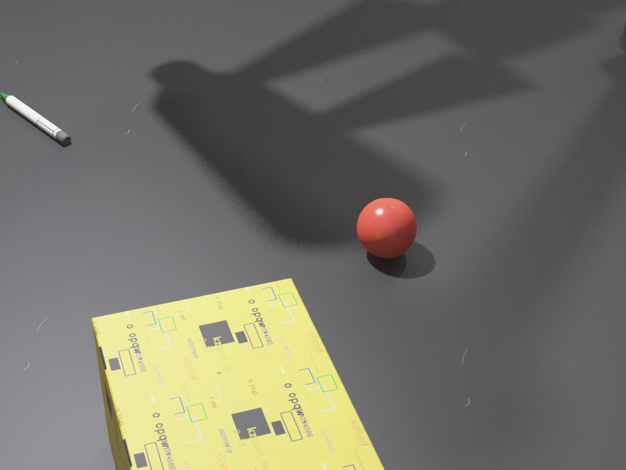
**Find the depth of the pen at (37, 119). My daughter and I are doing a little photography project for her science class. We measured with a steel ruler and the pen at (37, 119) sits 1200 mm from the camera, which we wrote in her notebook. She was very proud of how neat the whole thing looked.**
1200 mm

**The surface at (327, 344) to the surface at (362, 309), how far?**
53 mm

